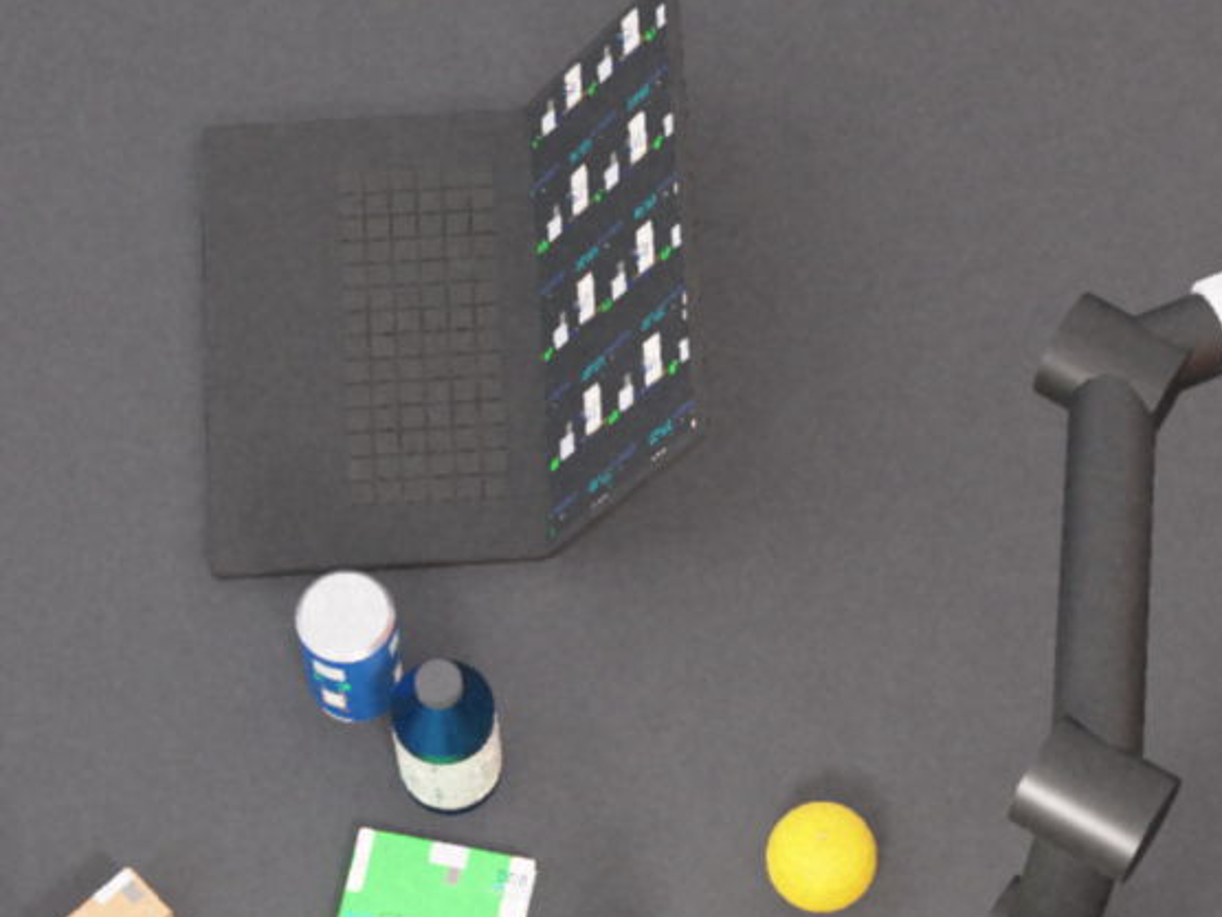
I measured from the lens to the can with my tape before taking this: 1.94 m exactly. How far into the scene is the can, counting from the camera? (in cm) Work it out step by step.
Distance = 194.0 cm (from the question)
There's nothing to calculate: the depth is 194.0 cm.
